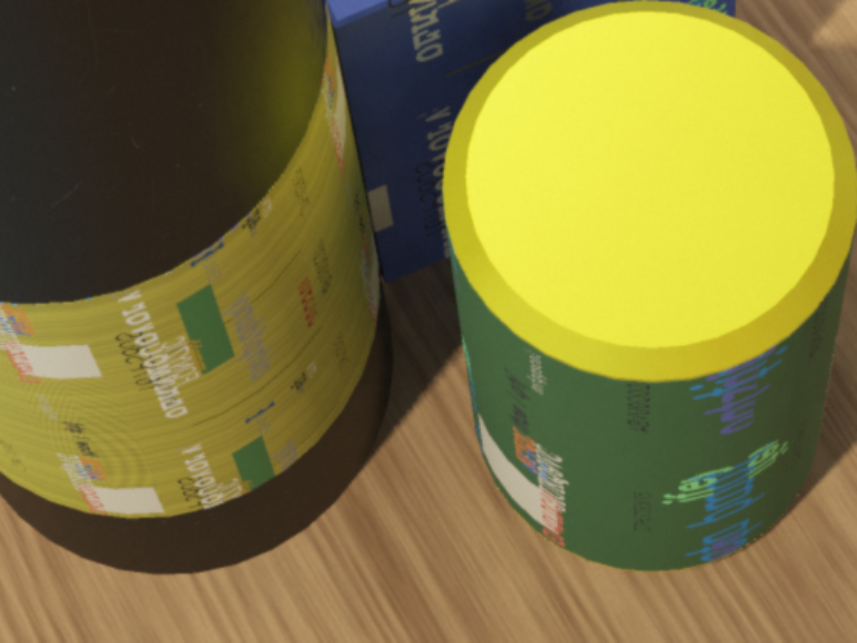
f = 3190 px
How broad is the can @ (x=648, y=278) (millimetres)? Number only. 64
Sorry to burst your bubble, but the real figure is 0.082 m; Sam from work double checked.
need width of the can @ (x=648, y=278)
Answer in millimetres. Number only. 82
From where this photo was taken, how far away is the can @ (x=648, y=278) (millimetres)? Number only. 642
